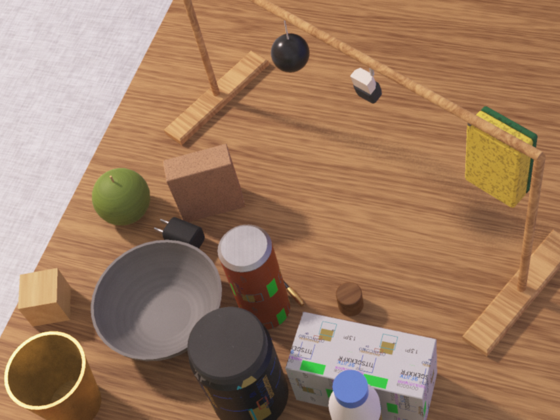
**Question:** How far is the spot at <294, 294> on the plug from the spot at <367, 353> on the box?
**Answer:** 15.2 cm

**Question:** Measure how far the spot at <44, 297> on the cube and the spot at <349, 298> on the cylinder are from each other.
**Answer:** 32.8 cm

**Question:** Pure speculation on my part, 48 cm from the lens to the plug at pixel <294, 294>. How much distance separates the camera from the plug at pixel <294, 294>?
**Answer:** 99.2 cm

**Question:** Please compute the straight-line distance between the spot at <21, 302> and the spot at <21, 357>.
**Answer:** 9.4 cm

